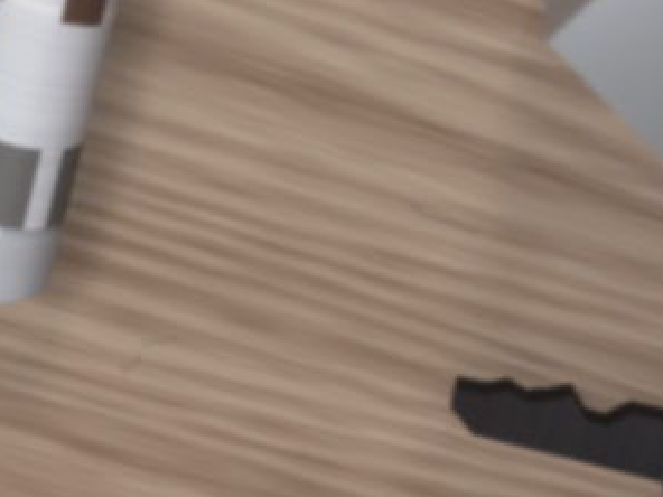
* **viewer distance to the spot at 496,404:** 131 millimeters.
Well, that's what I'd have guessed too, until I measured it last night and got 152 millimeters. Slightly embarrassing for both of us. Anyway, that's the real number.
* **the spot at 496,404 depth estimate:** 152 millimeters.
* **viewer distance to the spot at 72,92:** 137 millimeters.
